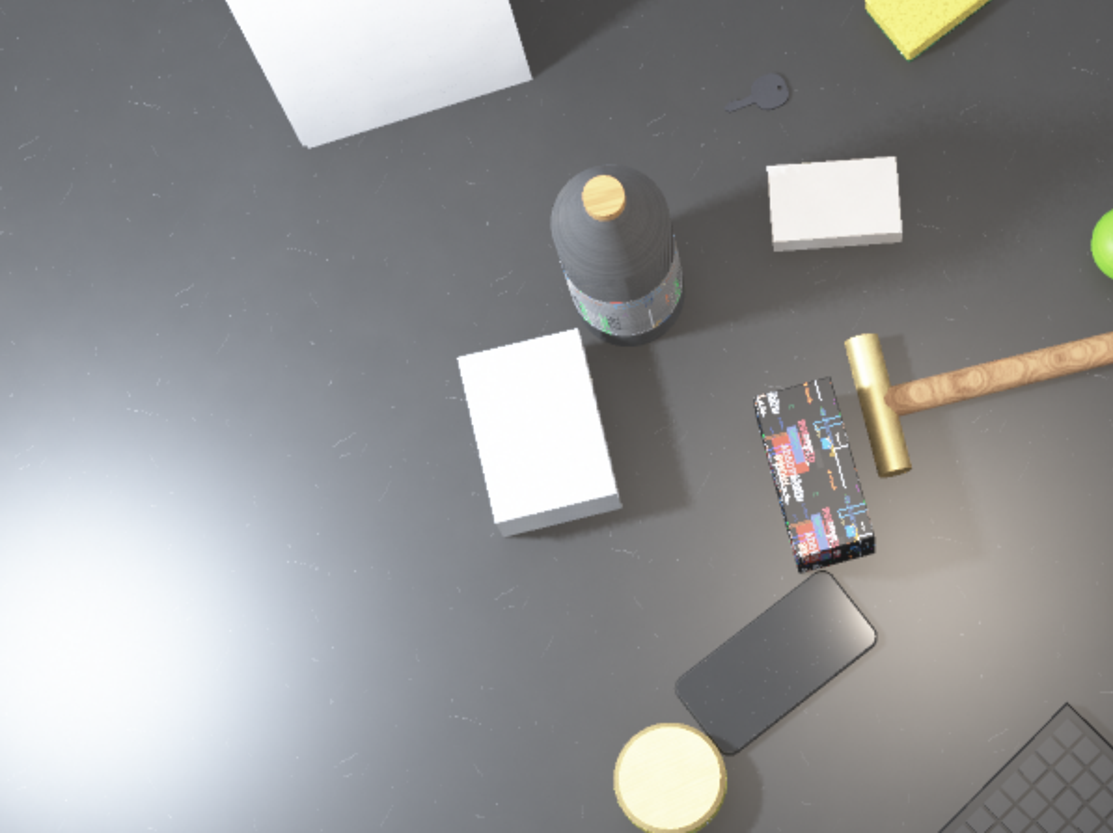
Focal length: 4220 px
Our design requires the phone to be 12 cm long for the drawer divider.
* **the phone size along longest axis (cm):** 15
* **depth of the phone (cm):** 325
